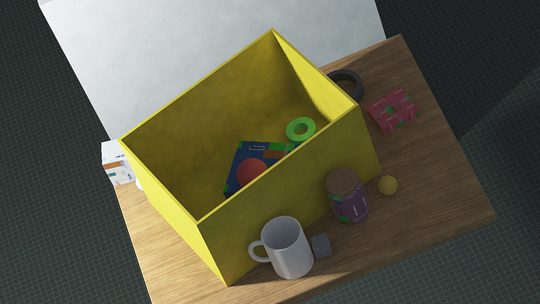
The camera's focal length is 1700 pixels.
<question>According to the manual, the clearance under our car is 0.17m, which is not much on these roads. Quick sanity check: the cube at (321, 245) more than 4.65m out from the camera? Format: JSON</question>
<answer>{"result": false}</answer>
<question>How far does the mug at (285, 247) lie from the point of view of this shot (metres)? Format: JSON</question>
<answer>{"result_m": 3.43}</answer>
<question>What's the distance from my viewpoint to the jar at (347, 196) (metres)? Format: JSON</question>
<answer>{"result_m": 3.35}</answer>
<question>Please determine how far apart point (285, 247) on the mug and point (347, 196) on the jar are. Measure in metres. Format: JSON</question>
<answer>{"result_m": 0.18}</answer>
